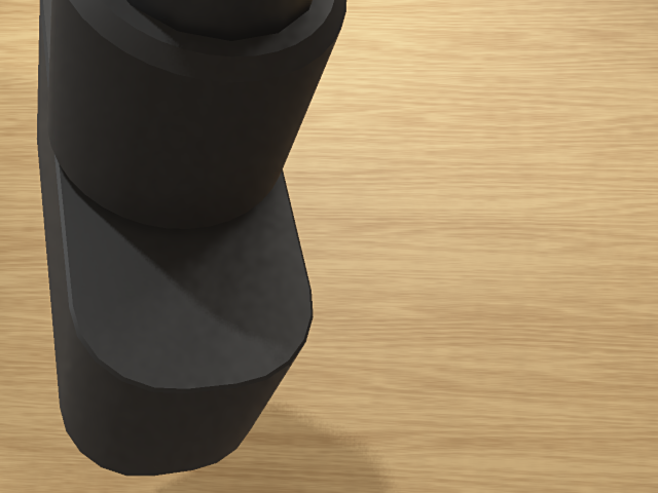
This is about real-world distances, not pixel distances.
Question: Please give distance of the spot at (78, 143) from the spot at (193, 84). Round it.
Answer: 4 centimeters

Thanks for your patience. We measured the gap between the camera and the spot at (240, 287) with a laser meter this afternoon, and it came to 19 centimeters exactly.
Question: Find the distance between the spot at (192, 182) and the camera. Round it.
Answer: 18 centimeters

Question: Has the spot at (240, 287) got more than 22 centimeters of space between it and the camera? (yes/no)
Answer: no

